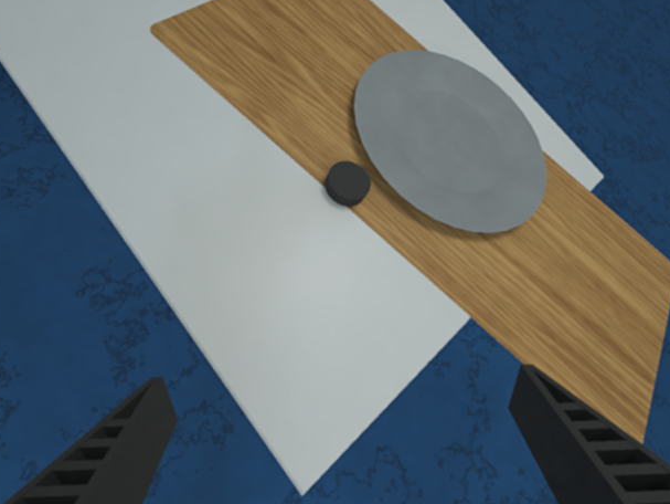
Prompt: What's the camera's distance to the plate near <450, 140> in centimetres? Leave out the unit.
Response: 39.3

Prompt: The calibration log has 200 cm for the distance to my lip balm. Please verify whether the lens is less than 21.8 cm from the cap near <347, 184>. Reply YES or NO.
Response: NO.

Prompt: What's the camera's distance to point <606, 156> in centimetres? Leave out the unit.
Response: 168.7

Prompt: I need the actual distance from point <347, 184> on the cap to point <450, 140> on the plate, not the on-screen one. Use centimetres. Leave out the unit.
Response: 16

